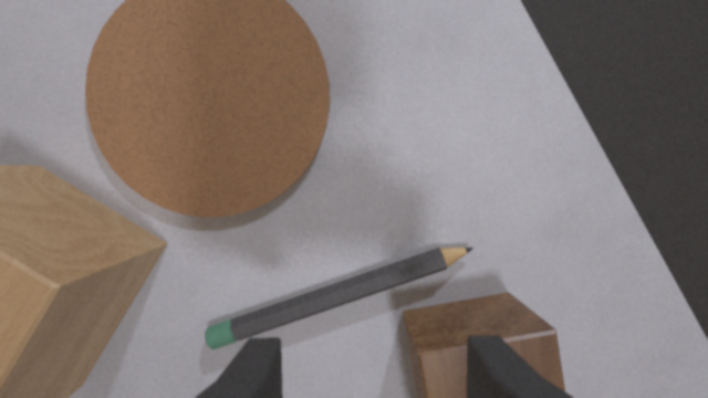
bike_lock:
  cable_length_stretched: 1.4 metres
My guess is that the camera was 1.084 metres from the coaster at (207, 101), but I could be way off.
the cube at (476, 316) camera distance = 0.167 metres.
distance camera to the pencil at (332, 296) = 0.18 metres.
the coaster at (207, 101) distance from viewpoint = 0.18 metres.
